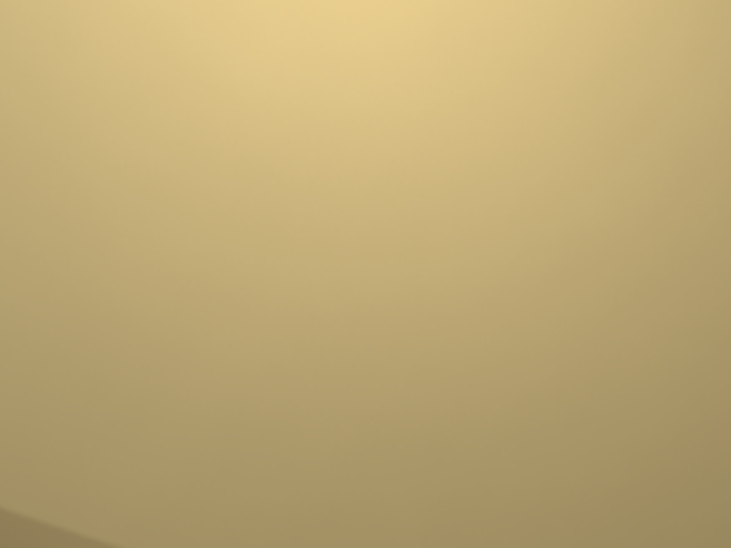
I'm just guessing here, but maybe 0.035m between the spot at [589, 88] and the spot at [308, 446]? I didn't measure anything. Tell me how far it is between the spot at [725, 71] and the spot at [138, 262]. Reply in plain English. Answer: Around 0.134m, point to point.
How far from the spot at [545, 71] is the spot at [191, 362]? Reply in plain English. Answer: About 0.104m, straight-line.
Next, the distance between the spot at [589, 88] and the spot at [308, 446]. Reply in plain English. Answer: roughly 0.108m
